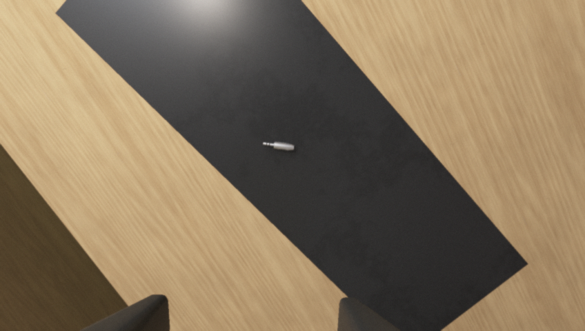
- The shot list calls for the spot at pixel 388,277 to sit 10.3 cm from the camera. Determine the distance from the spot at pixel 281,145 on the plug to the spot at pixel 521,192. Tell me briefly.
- Just about 32.4 cm.
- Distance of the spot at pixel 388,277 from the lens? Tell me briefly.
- 45.3 cm, roughly.
